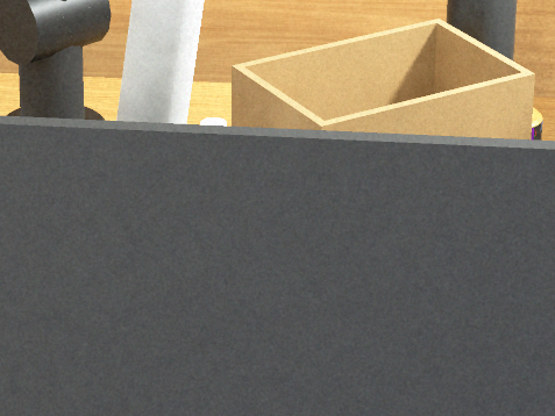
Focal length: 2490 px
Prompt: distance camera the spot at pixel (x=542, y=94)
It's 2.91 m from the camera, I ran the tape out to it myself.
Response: 2.91 m, as you mentioned.

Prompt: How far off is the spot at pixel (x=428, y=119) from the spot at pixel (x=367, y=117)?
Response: I get 0.07 m.

